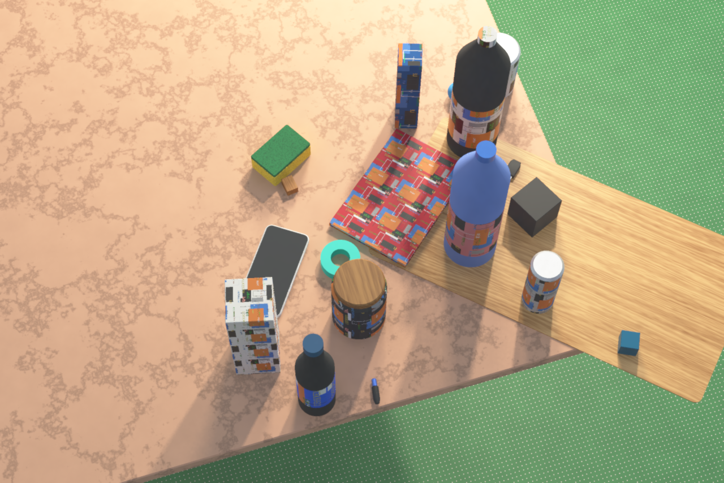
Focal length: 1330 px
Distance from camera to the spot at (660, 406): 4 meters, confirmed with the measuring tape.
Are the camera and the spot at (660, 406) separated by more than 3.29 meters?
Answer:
Yes
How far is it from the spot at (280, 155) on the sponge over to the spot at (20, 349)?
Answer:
Approx. 0.7 meters
